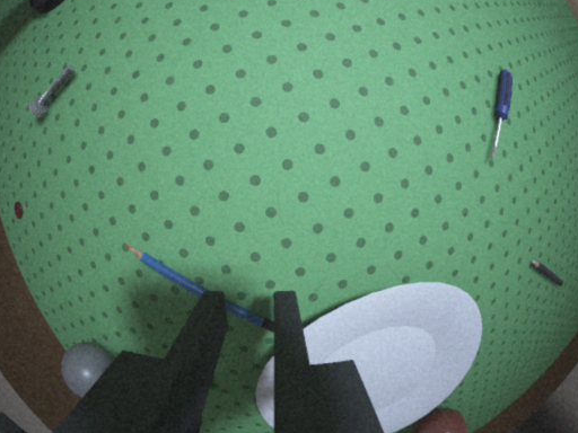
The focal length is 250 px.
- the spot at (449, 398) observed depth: 19.4 centimetres
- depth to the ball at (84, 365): 12.2 centimetres
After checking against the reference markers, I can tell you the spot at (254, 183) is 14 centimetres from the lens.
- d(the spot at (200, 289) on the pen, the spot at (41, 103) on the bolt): 19.9 centimetres
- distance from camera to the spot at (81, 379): 11.4 centimetres
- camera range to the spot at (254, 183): 14 centimetres
